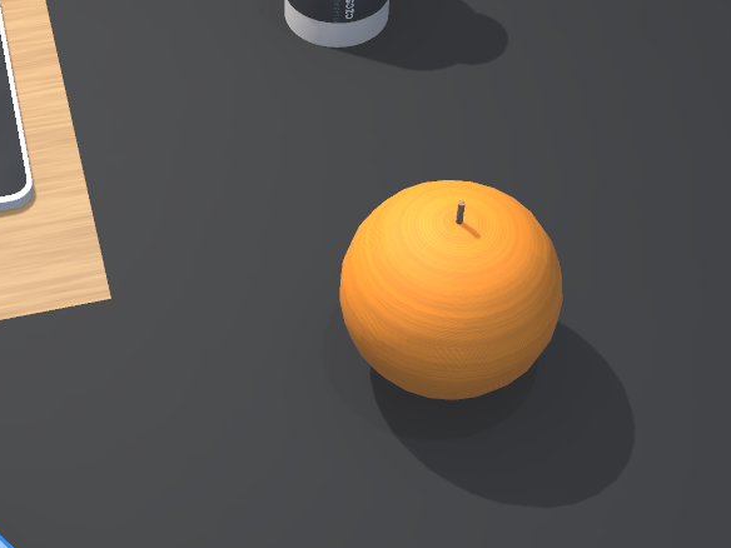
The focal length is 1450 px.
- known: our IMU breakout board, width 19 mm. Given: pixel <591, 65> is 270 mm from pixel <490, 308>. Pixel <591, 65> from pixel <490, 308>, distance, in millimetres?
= 270
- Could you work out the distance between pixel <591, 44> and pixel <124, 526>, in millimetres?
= 409
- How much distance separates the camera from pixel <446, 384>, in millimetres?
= 654
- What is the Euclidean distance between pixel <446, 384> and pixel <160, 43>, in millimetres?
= 316
